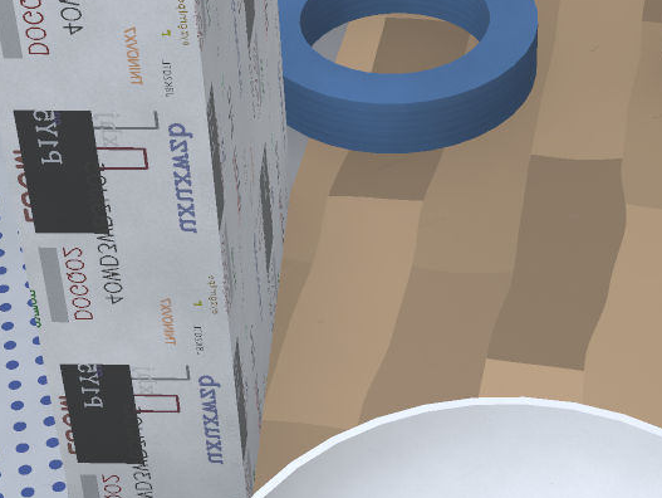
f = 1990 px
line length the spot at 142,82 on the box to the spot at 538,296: 0.231 m
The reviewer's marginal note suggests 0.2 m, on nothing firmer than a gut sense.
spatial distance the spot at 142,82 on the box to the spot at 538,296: 0.231 m
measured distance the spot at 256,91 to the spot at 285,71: 0.135 m
